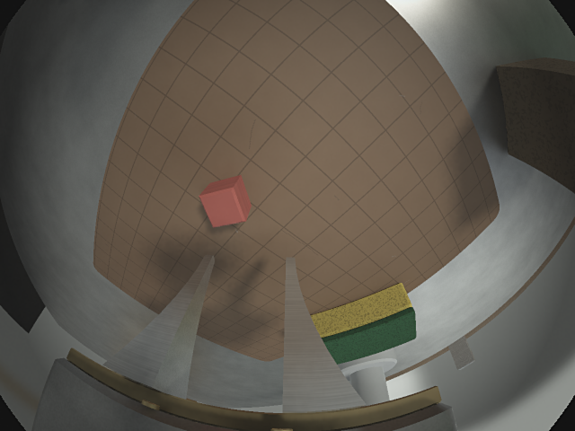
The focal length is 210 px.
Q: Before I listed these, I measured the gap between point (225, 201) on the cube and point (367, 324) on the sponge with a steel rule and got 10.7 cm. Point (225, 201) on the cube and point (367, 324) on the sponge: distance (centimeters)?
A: 10.7 cm
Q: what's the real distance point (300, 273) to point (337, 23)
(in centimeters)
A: 12.3 cm
